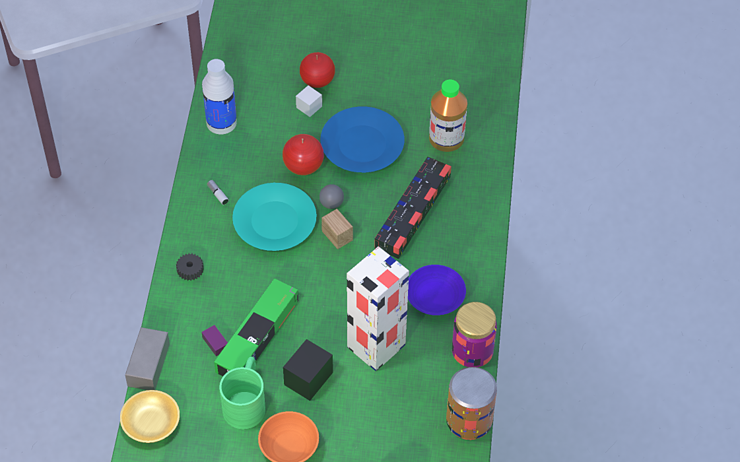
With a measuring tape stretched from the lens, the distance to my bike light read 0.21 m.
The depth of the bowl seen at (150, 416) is 2.72 m.
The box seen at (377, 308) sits 2.62 m from the camera.
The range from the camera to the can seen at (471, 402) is 2.62 m.
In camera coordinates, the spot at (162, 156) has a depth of 4.14 m.
